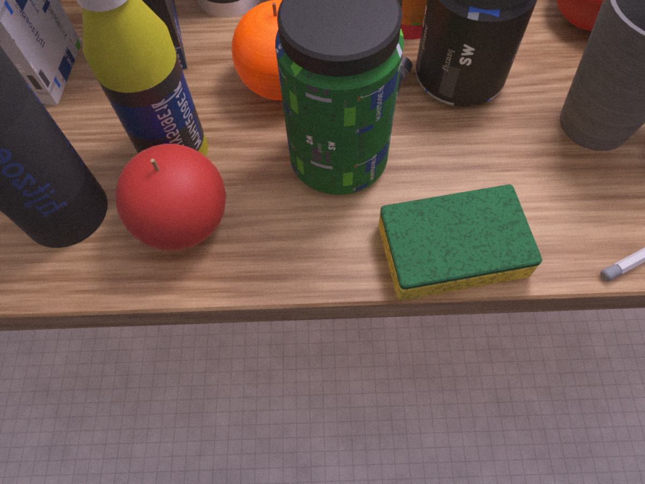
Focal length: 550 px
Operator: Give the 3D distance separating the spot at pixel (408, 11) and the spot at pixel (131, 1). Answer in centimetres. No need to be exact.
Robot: 23 centimeters or so.
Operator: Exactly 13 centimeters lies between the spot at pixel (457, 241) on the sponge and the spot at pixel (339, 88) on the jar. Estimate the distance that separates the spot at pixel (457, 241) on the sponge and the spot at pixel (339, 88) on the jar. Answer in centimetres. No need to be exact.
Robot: It comes to 13 centimeters.
